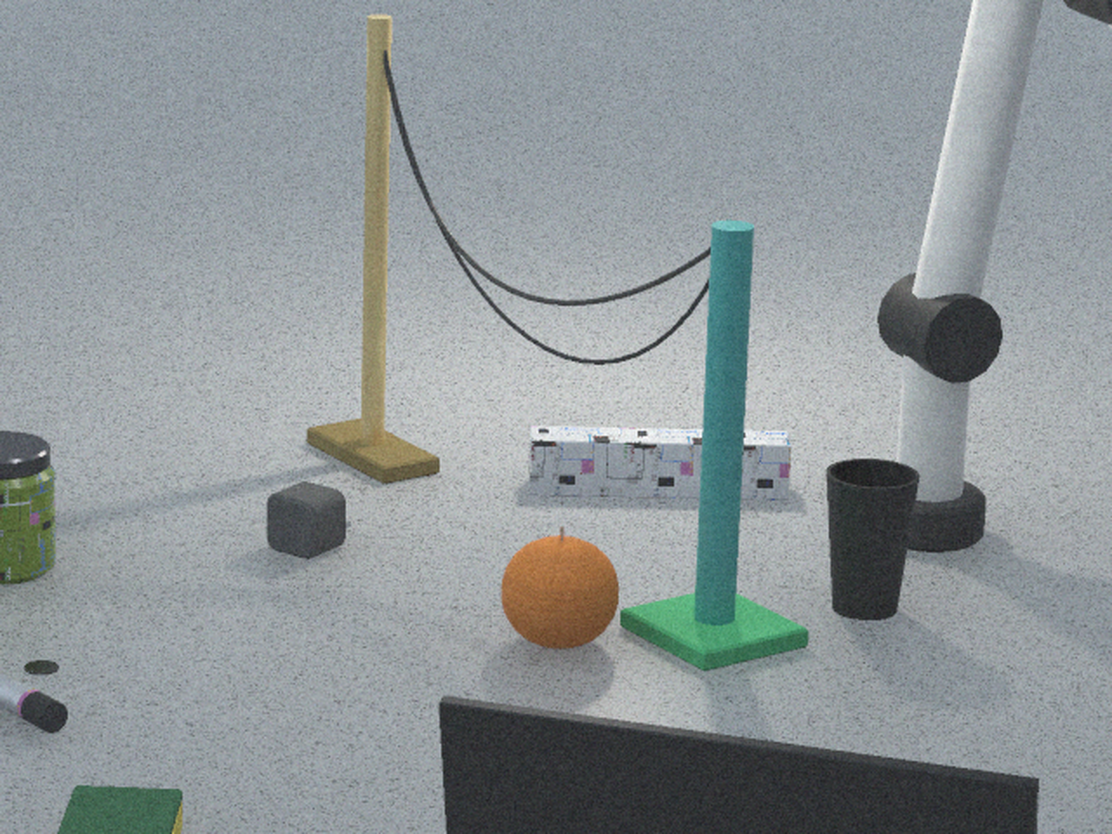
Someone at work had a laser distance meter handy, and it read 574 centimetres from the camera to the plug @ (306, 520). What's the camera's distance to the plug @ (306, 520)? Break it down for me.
Distance from the camera = 574.0 cm (as stated)
So the depth is 574.0 cm.
